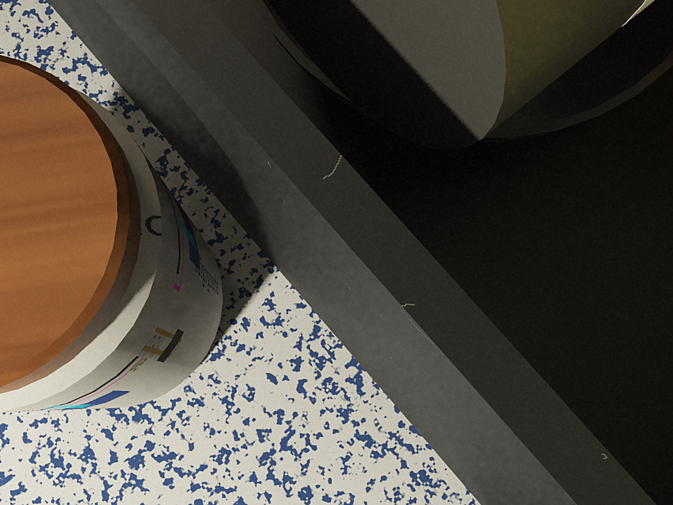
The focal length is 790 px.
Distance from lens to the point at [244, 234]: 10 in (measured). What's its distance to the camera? 10 in
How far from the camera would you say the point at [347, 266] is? 5 in
